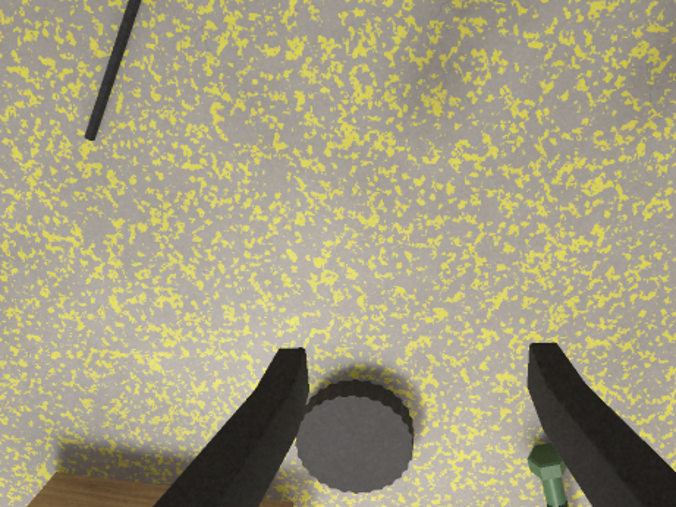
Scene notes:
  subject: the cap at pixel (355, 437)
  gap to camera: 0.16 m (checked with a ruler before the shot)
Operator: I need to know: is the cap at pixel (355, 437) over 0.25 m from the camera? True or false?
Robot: false
